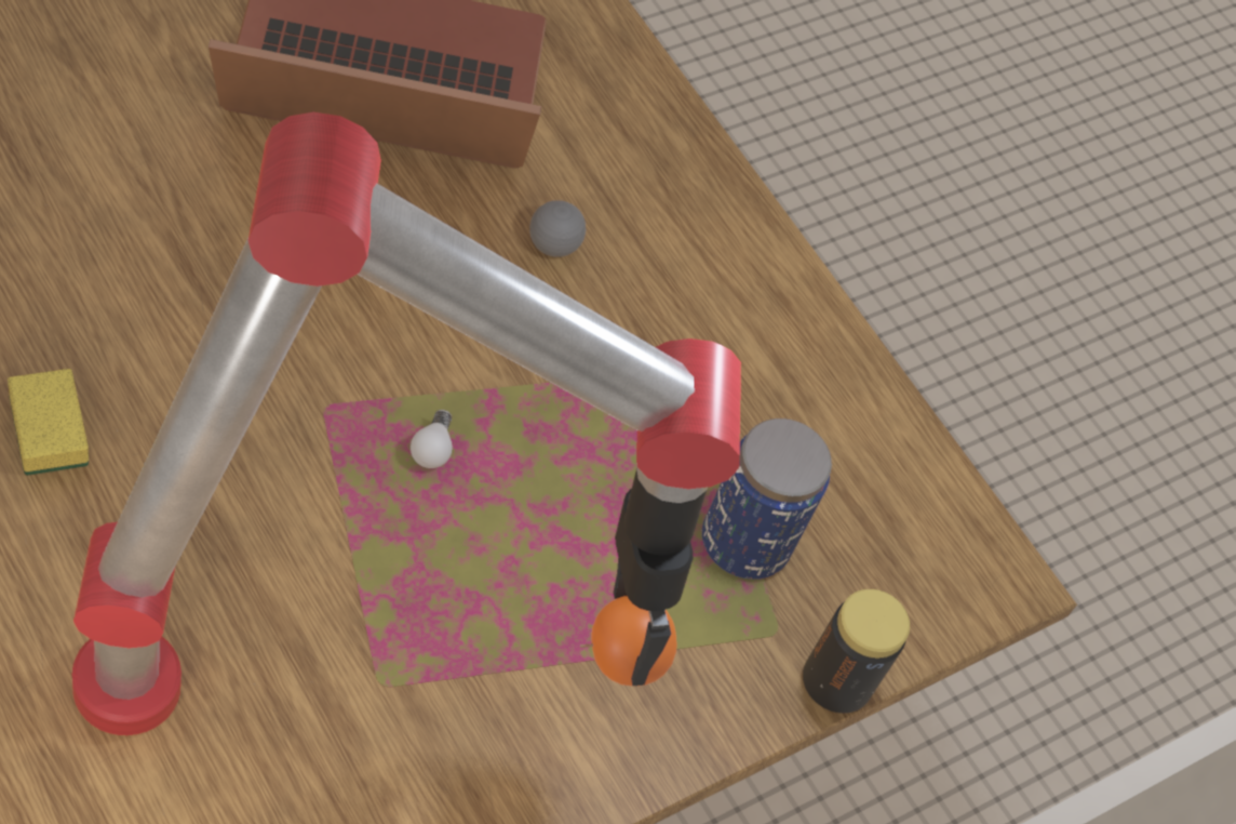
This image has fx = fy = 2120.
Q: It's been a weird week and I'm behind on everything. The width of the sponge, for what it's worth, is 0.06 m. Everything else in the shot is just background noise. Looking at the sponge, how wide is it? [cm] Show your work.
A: True size = 6.0 cm (your figure)
No estimate is needed, so the answer is 6.0 cm.
